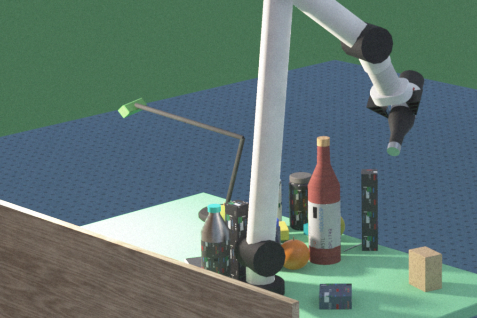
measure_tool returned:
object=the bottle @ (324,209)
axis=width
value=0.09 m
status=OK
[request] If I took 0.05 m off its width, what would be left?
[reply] 0.04 m
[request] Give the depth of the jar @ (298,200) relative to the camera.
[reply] About 5.88 m
